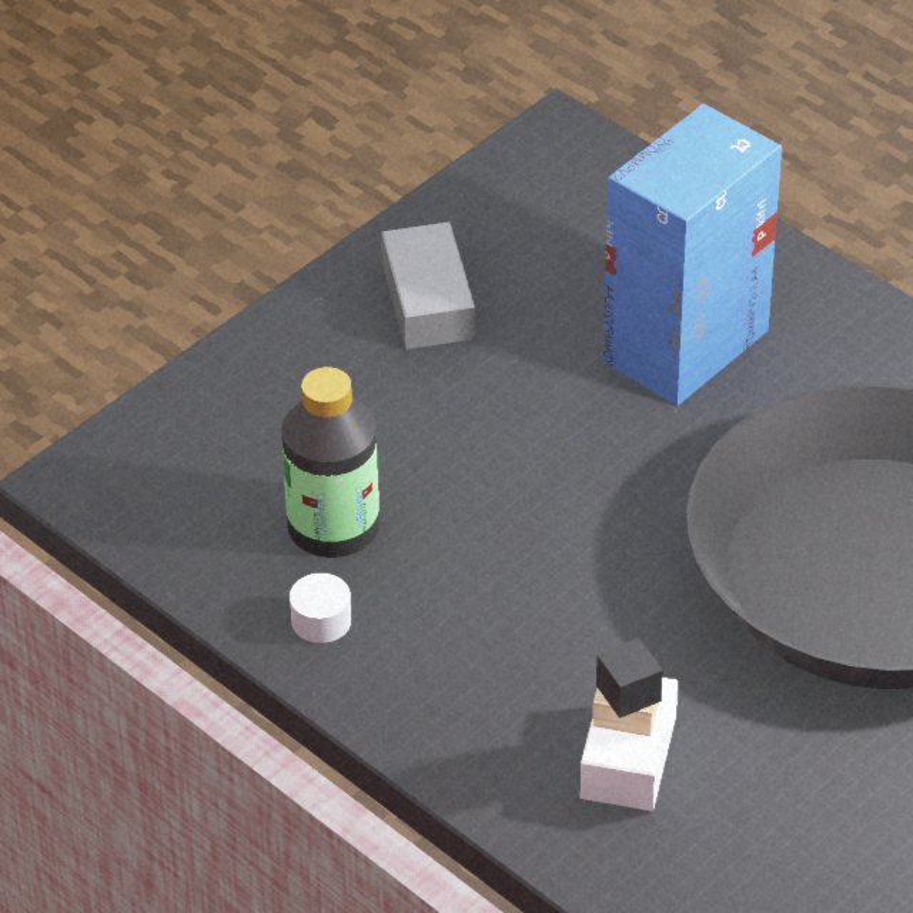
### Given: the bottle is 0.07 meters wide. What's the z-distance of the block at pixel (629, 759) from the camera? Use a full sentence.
The block at pixel (629, 759) has a depth from the camera of 2.54 meters.

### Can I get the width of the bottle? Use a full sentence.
The width of the bottle is 0.07 meters.

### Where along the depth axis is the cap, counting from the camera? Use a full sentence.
The z-distance from the camera to the cap is 2.68 meters.

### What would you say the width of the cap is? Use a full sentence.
The width of the cap is 0.04 meters.

